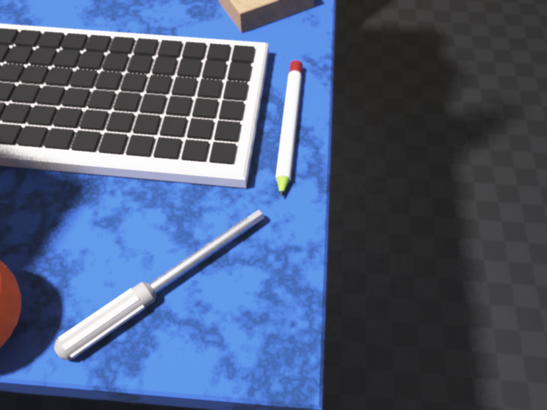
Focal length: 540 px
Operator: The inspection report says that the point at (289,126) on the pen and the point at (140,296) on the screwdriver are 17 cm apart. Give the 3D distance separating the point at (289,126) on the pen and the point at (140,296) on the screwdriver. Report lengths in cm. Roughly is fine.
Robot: 17 cm.
